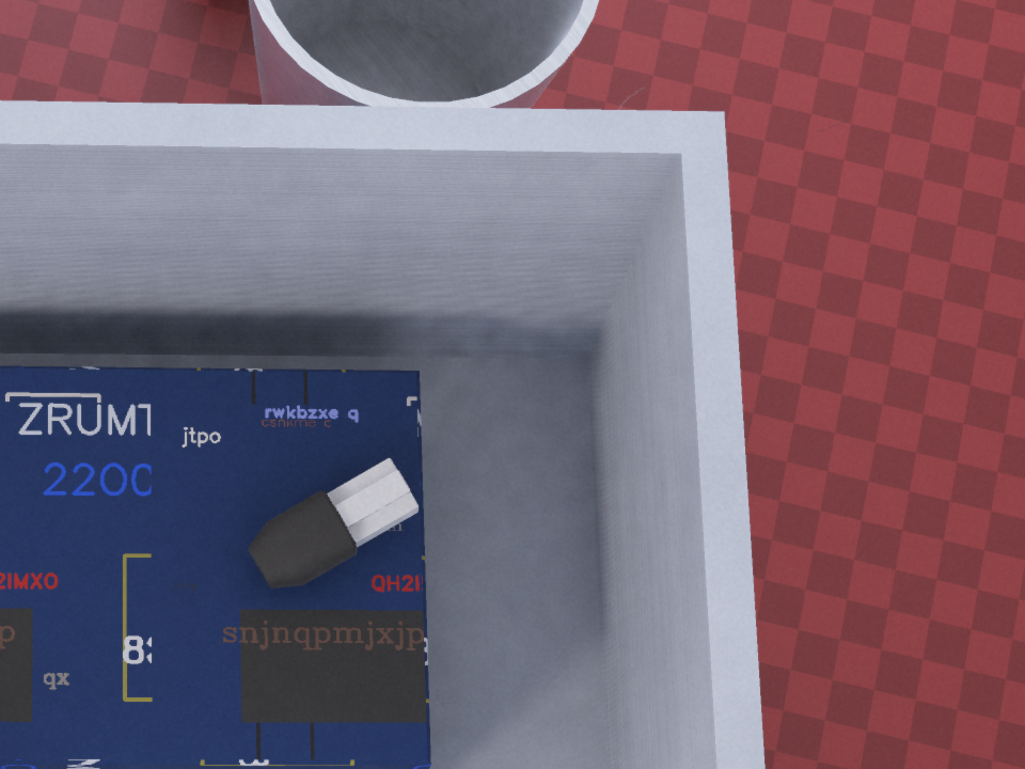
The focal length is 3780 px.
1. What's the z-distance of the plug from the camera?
29.8 inches from the camera.
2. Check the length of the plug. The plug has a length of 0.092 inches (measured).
That 0.092 inches doesn't fit this picture. I'd estimate 1.4 inches.
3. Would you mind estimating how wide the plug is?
roughly 0.6 inches
